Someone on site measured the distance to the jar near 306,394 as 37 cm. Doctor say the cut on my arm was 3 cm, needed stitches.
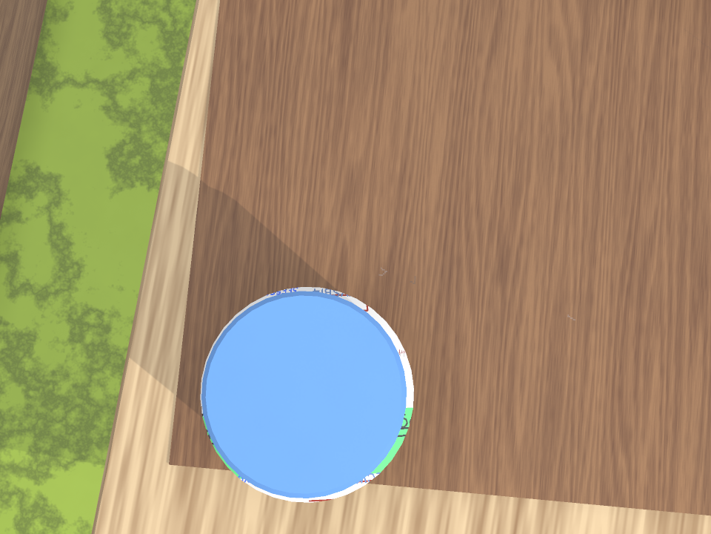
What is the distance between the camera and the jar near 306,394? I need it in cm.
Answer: 37
